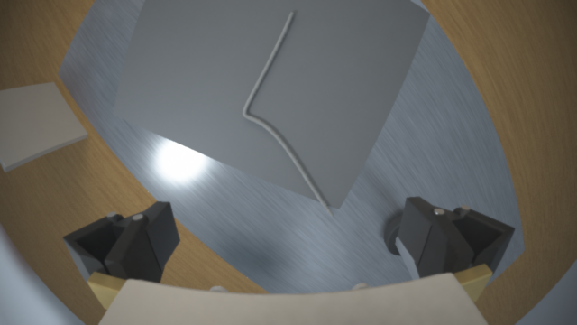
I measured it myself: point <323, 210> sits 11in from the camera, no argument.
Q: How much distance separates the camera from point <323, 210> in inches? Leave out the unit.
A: 11
